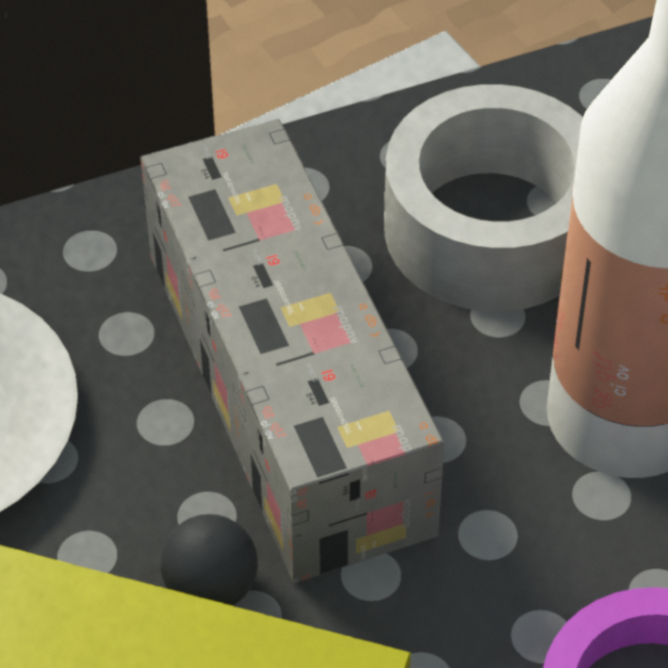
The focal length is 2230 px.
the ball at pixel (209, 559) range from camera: 95.4cm.
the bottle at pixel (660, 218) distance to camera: 88.8cm.
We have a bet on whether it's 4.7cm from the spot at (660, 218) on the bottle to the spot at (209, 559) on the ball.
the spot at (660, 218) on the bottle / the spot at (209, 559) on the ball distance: 24.2cm.
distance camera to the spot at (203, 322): 102.2cm.
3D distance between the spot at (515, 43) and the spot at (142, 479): 149cm.
